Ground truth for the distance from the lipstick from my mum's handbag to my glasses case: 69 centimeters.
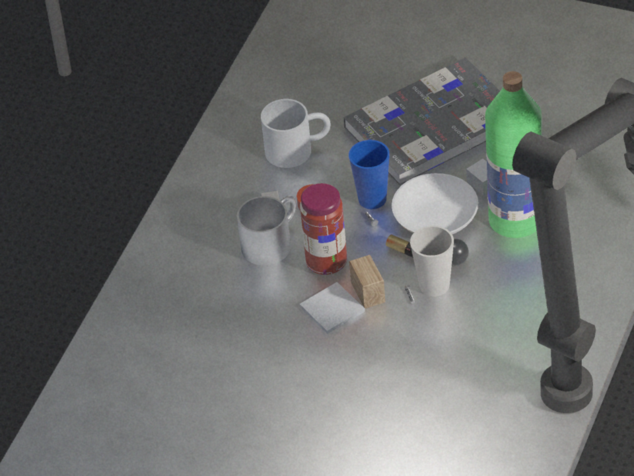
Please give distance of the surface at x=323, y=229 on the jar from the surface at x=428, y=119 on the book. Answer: It's about 38 centimeters.
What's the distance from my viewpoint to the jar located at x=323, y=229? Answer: Roughly 423 centimeters.
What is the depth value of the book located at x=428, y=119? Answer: Somewhere near 451 centimeters.
